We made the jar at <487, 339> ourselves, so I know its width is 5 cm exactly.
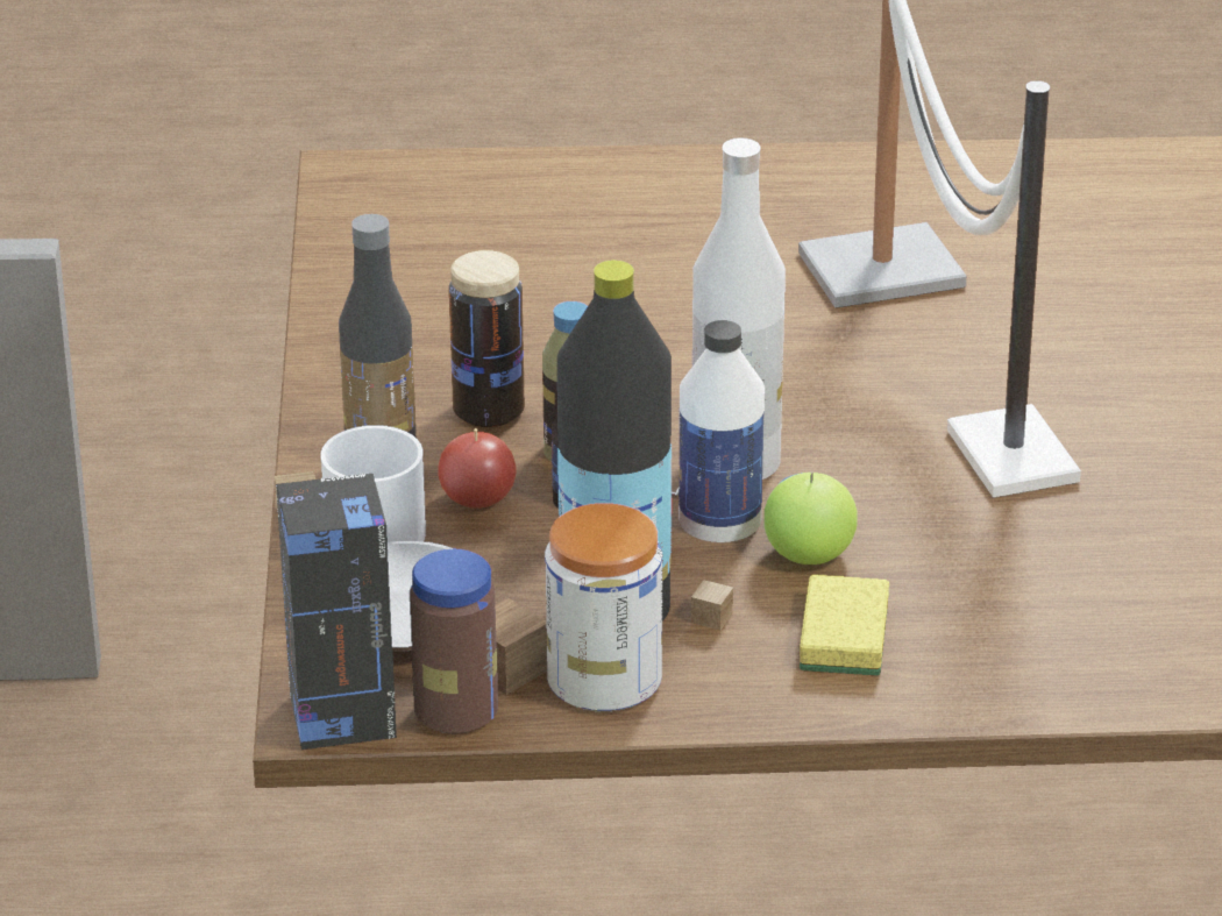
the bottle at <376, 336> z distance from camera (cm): 244
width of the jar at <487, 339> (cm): 5
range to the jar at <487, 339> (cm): 252
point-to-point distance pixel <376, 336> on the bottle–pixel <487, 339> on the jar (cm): 10
